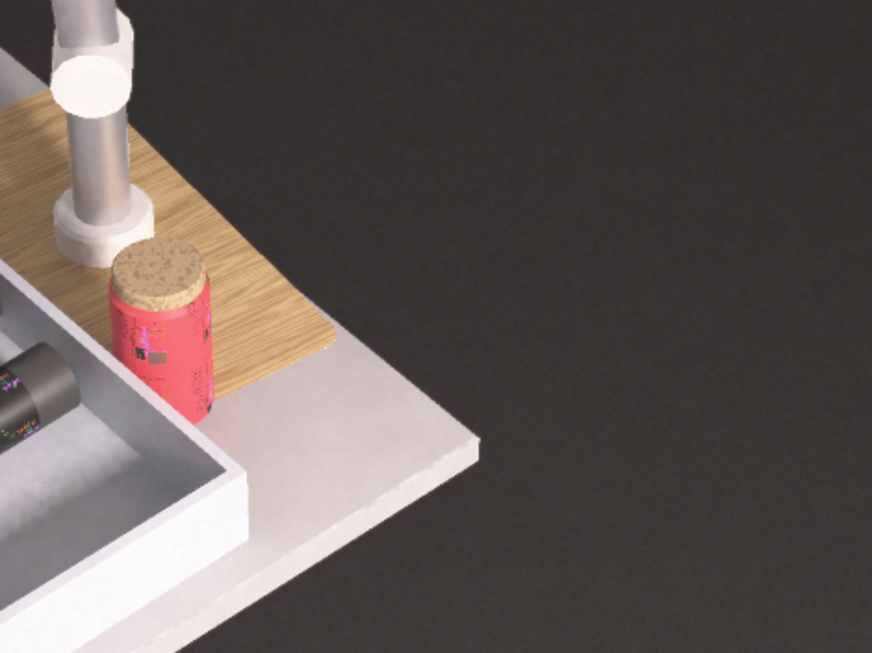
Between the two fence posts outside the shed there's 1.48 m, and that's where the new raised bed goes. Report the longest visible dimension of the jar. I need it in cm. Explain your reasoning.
Distance from the camera: about 211.8 cm
Edge pixels: (157, 238), (163, 399)
Size in pixels = sqrt((163 - 157)^2 + (399 - 238)^2) = 161 px
Focal length: about 2700 px
True size = distance from the camera * size in pixels / focal length = 211.8 * 161 / 2700 = 12.6 cm
